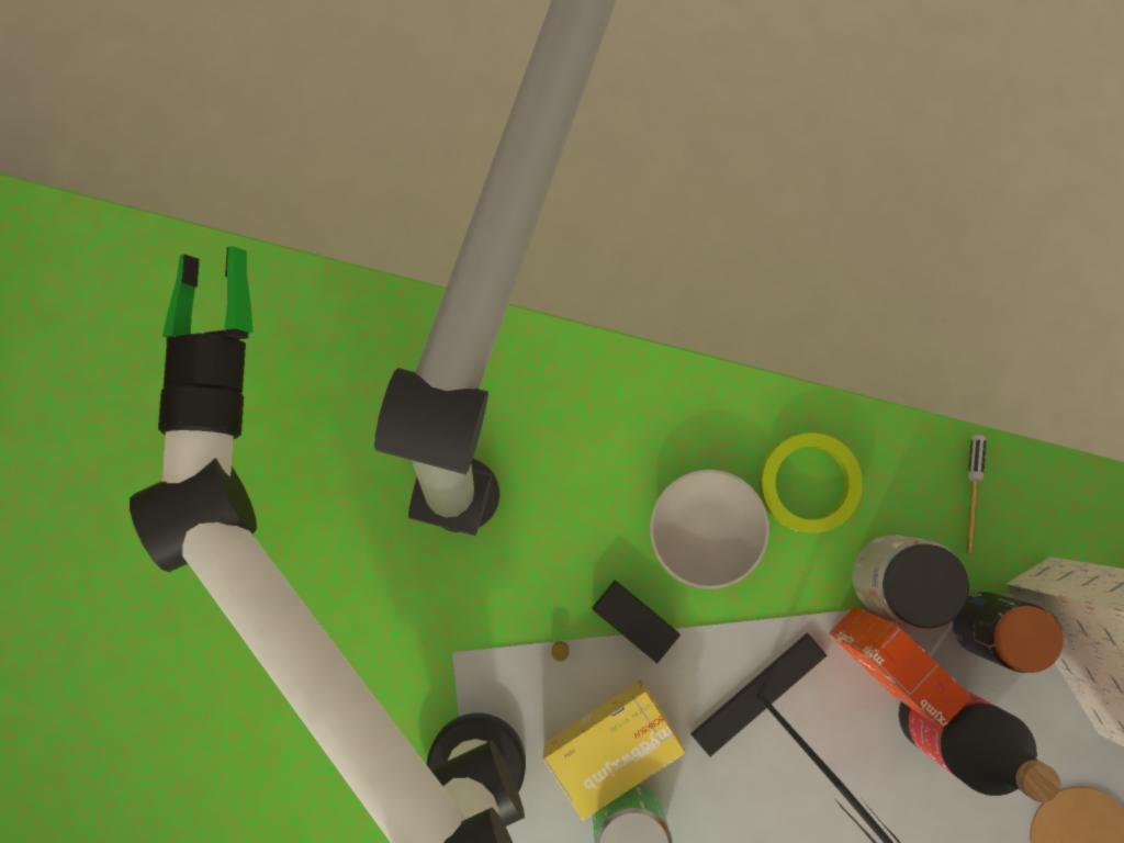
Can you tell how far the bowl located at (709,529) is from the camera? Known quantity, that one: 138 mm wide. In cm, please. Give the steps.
Actual size ≈ 13.8 cm (given)
Endpoints: (656, 502), (762, 555)
Size in the image = √((762 − 656)² + (555 − 502)²) = 119 px
Focal length ≈ 1300 px
Distance = focal length × actual size / size in the image = 1300 × 13.8 / 119 = 150.8 cm
